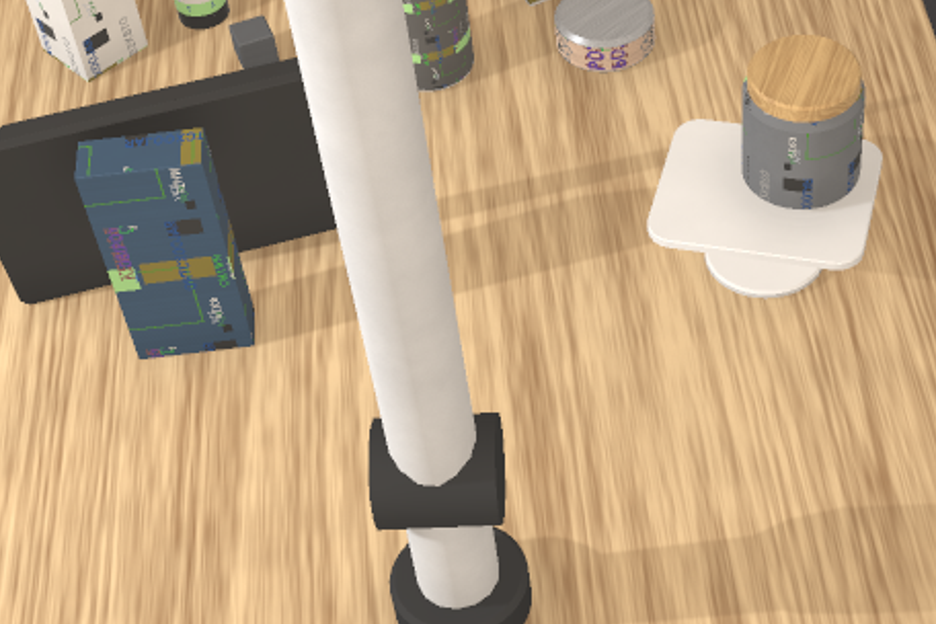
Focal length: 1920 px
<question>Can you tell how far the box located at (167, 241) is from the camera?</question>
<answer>4.4 feet</answer>
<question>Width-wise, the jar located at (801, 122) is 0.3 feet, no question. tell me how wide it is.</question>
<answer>0.3 feet</answer>
